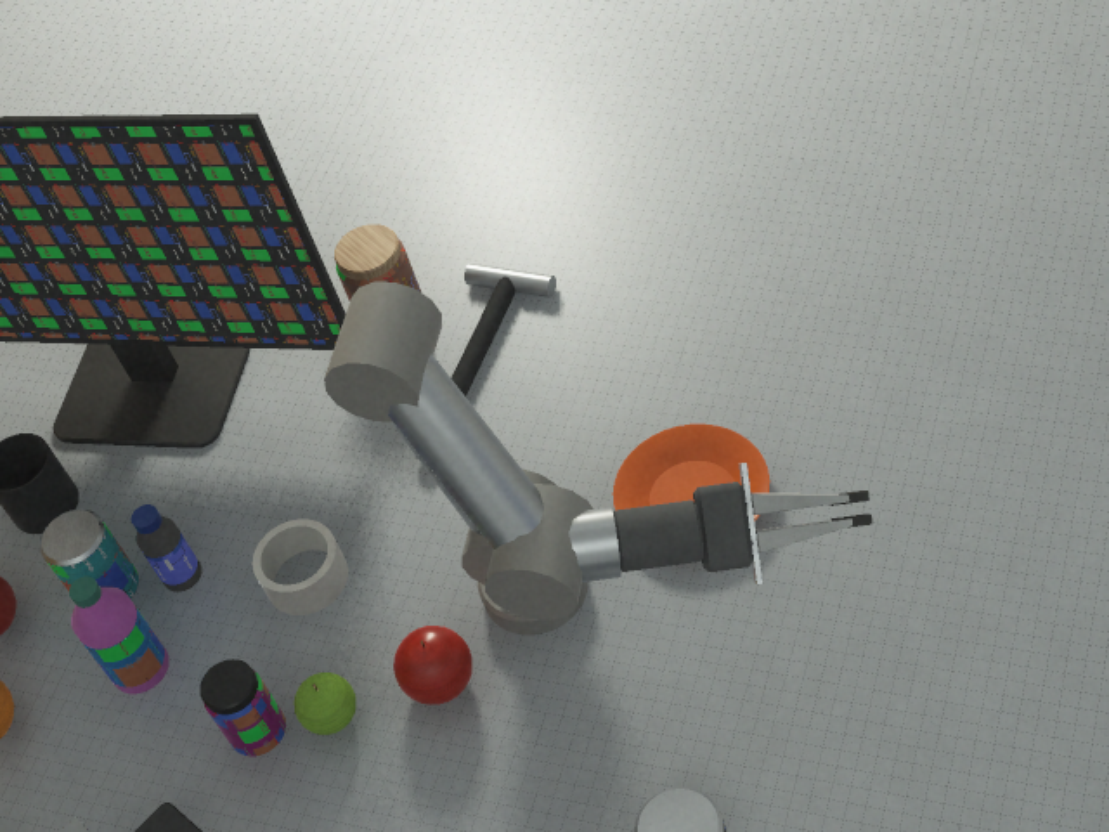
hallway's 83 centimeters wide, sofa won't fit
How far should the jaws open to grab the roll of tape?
9 centimeters.
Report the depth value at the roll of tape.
210 centimeters.
